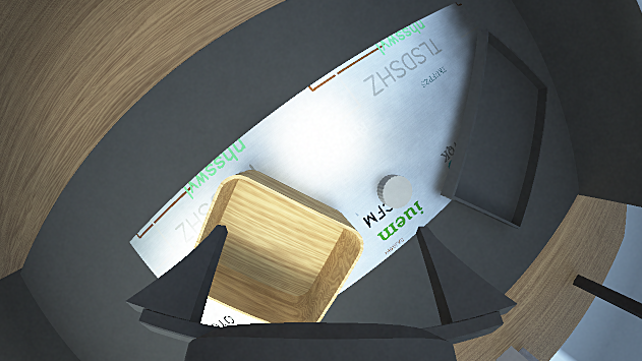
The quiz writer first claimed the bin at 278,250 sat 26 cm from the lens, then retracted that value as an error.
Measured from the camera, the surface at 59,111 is 79.2 cm away.
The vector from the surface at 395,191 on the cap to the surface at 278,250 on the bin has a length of 17.2 cm.
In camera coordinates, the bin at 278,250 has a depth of 31.1 cm.
